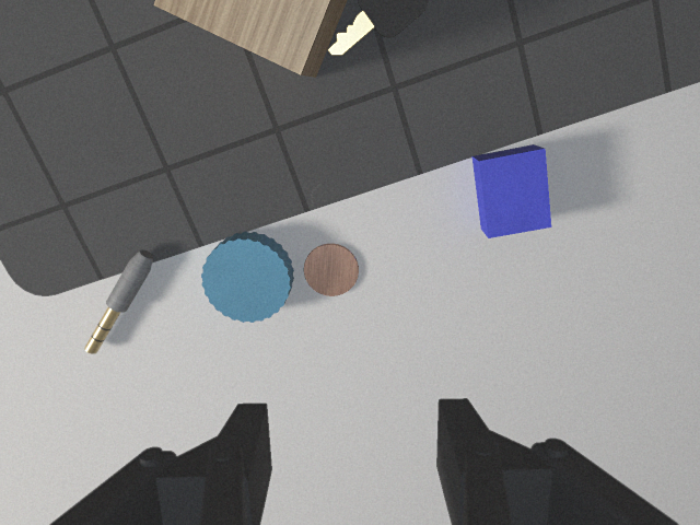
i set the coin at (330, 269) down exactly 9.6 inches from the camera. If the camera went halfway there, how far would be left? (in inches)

4.8

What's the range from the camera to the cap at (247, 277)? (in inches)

9.2

